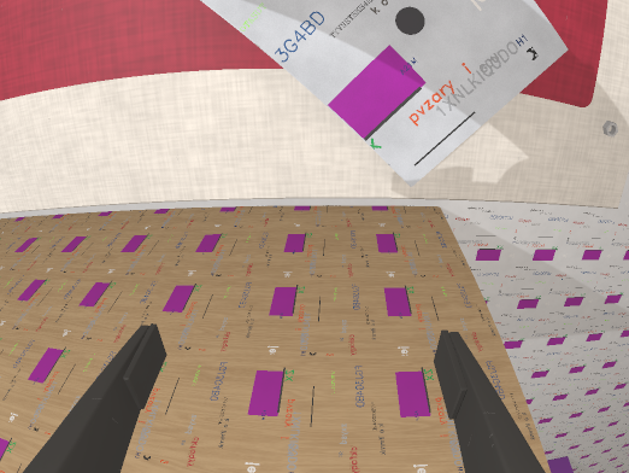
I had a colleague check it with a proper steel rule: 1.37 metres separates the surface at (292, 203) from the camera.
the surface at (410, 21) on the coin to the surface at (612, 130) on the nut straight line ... 0.26 metres.
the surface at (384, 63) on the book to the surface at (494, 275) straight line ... 1.407 metres.
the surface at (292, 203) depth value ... 1.37 metres.
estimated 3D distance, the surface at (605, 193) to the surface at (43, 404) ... 1.035 metres.
